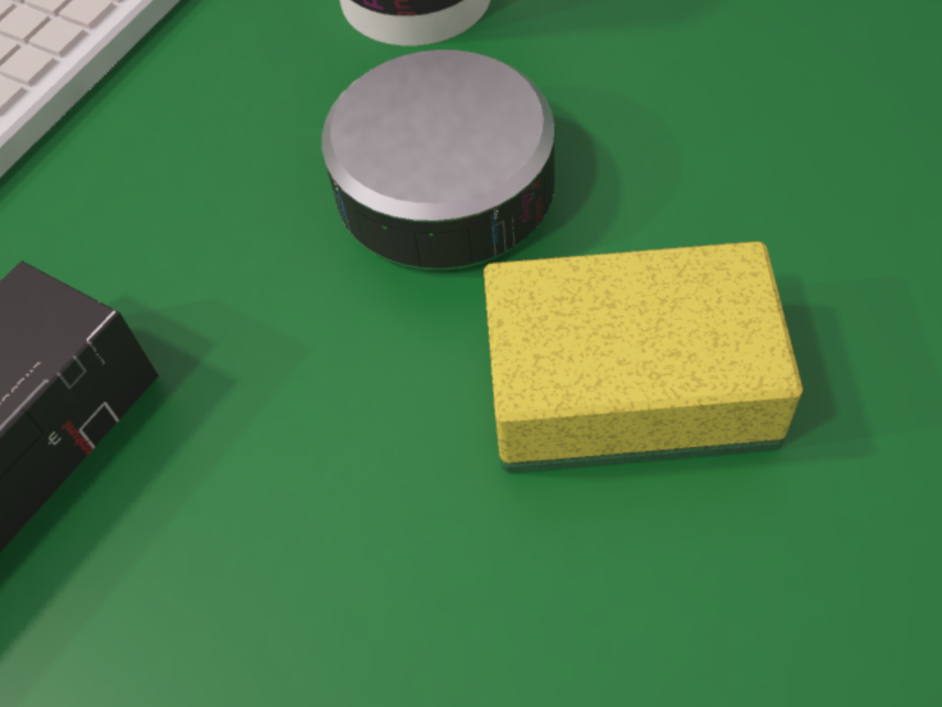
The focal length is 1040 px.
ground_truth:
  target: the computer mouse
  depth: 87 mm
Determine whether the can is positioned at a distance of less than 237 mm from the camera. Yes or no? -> No.
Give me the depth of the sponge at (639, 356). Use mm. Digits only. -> 322
